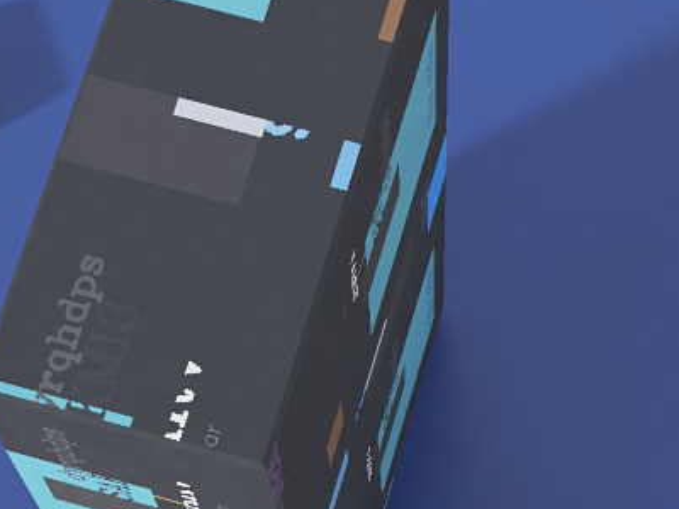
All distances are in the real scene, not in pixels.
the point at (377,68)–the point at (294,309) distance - 34 mm
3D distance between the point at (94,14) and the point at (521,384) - 118 mm
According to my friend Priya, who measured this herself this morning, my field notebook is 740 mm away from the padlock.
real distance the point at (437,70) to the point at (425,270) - 71 mm
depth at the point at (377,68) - 323 mm
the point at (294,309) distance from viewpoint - 312 mm
